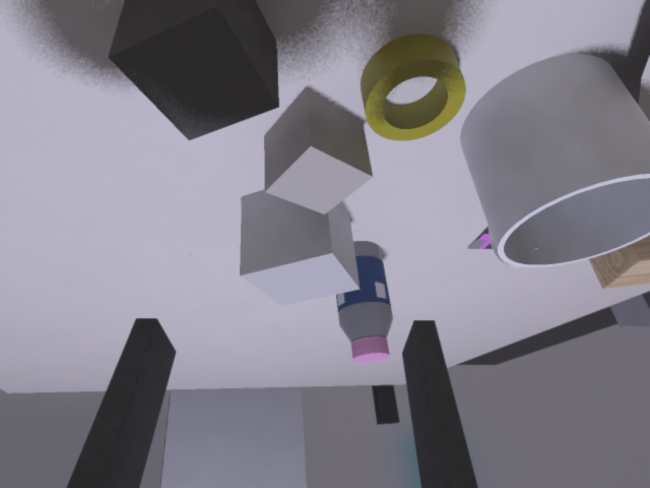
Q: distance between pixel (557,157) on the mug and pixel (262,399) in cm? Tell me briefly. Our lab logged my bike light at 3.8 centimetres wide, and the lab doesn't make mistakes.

Straight-line distance, pixel (557,157) on the mug to pixel (262,399): 136.2 centimetres.

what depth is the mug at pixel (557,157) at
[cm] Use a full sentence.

The distance from the camera to the mug at pixel (557,157) is 17.4 centimetres.

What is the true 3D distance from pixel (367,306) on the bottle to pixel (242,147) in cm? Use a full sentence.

The segment joining pixel (367,306) on the bottle and pixel (242,147) has a length of 15.8 centimetres.

